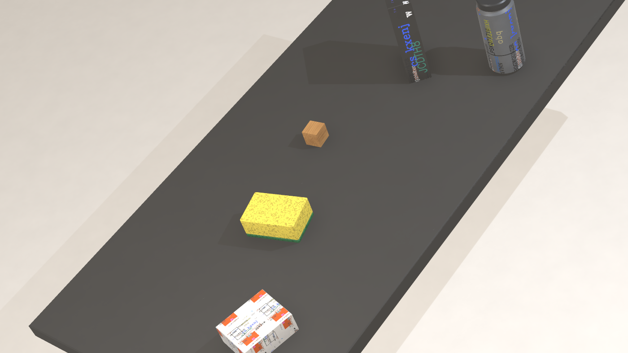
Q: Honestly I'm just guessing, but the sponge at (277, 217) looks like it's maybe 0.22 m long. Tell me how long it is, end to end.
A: Estimated 0.11 m.
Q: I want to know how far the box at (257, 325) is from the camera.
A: It's 1.75 m away.
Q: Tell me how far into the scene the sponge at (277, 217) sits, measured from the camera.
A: I'd estimate 1.89 m.
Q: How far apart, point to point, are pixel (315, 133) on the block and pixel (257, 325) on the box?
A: roughly 0.4 m
